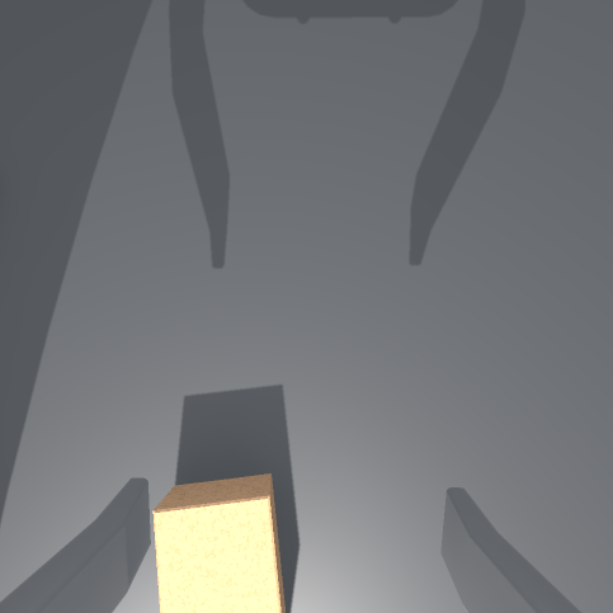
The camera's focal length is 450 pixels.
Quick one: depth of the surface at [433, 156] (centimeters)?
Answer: 21.9 cm
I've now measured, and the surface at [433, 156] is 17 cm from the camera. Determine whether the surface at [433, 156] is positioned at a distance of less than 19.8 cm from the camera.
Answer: Yes
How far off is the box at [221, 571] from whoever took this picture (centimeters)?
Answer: 12.3 cm
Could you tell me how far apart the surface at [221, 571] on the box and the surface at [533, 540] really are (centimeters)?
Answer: 10.5 cm
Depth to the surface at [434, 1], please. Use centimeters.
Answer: 17.8 cm
